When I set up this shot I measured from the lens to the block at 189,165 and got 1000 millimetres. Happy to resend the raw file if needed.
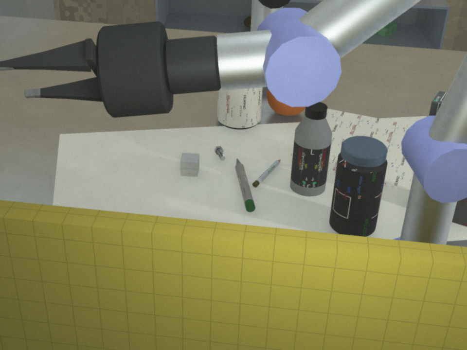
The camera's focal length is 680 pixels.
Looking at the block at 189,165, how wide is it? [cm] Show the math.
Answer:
Distance from the camera: about 100.0 cm (as stated)
Endpoints: (180, 164), (199, 165)
Size in the image = sqrt((199 - 180)^2 + (165 - 164)^2) = 19 px
Actual size = distance from the camera * size in the image / focal length = 100.0 * 19 / 680 = 2.8 cm
